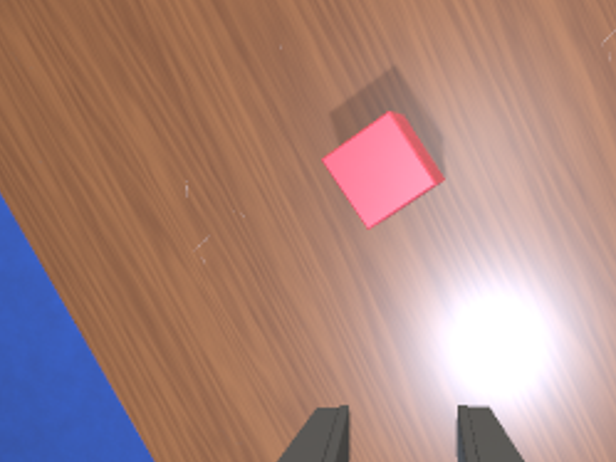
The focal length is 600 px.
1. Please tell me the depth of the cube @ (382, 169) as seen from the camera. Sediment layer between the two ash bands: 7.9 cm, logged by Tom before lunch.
32.4 cm
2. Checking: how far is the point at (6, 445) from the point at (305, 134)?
158 cm
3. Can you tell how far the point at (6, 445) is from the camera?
164.8 cm
